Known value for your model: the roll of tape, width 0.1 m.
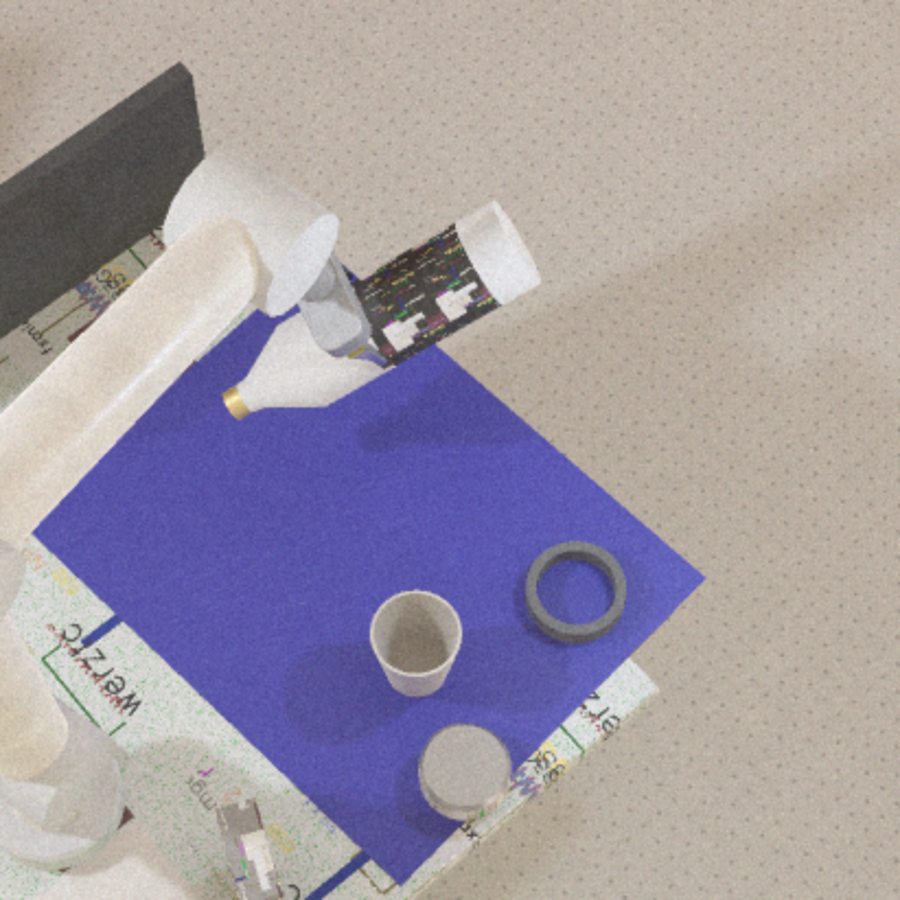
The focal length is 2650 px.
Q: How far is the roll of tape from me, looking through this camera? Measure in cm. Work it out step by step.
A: Physical size = 10.0 cm, as given
Opposite edges: (526, 592), (625, 592)
Apparent size = 625 - 526 = 99 px
Distance from the camera = focal length * physical size / apparent size = 2650 * 10.0 / 99 = 267.7 cm
